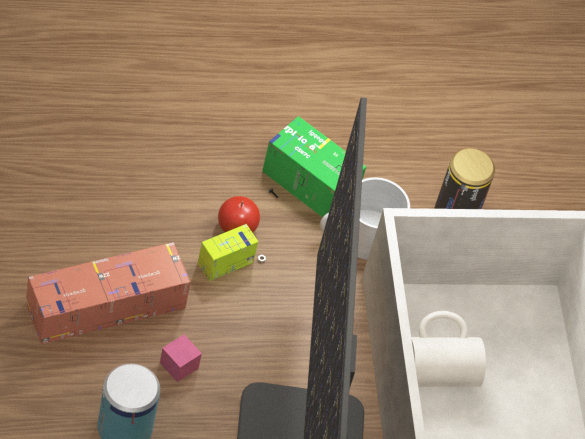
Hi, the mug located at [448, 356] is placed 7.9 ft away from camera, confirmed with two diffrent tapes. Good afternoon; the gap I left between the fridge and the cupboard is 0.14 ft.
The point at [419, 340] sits 7.9 ft from the camera.
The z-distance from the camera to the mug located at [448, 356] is 7.9 ft.
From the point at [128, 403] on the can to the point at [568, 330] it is 1.8 ft.
